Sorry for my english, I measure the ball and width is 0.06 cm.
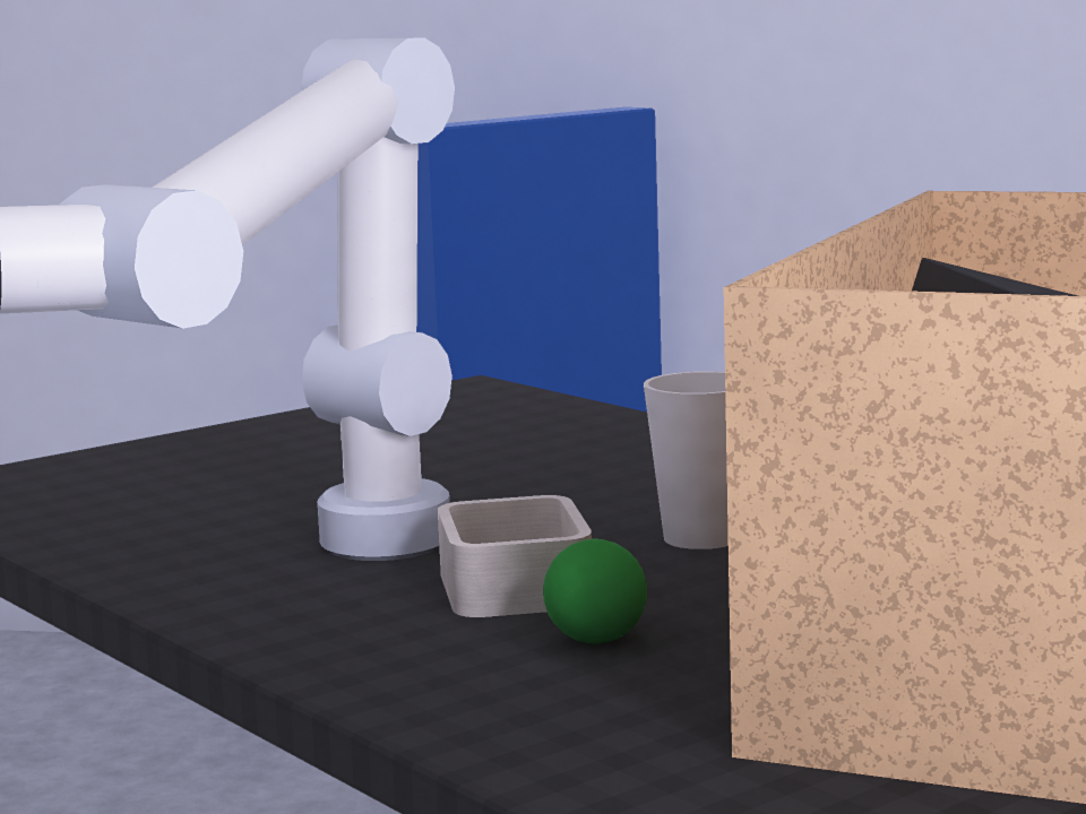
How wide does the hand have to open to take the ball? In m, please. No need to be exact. I think there's been a mix-up: it looks like 0.06m, not 0.06 cm.
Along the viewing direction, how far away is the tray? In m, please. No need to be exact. Roughly 1.13m.
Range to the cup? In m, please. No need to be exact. Close to 1.23m.
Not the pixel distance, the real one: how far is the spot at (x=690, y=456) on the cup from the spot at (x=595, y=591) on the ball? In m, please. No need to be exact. Around 0.2m.
